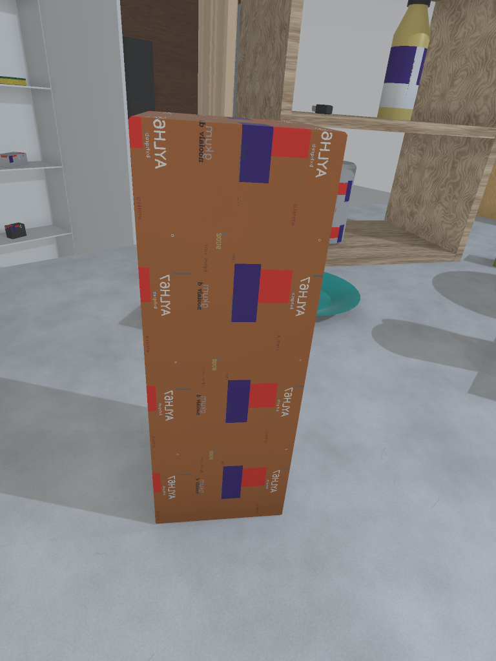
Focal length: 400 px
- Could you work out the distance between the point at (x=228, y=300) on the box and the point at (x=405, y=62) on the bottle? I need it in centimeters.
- 59.3 cm
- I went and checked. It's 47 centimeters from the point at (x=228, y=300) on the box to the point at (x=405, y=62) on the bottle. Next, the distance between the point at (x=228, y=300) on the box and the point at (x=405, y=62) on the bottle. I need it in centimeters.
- 47 cm
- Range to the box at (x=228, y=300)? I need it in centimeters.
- 12.5 cm
